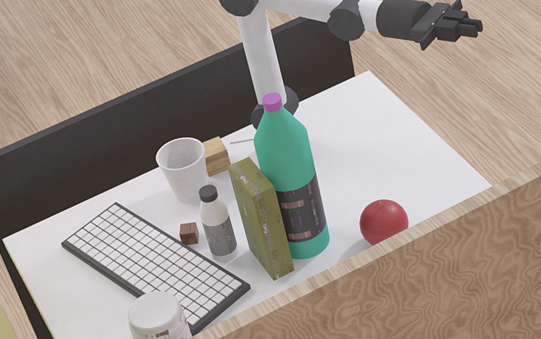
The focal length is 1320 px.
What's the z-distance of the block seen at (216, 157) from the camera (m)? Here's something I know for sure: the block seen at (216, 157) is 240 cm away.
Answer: 2.4
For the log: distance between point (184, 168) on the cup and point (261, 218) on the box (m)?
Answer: 0.26
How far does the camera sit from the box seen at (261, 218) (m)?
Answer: 2.1
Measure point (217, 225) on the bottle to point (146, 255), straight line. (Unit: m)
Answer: 0.16
